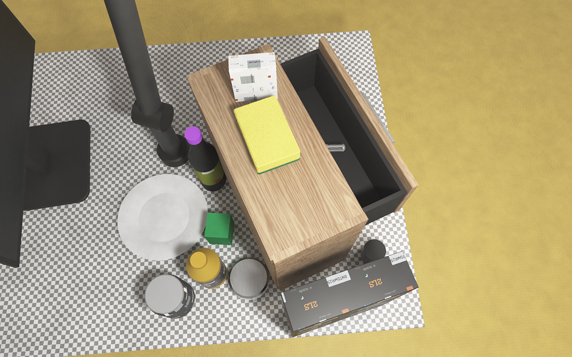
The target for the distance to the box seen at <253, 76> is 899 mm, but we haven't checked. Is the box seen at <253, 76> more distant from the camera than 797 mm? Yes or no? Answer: No
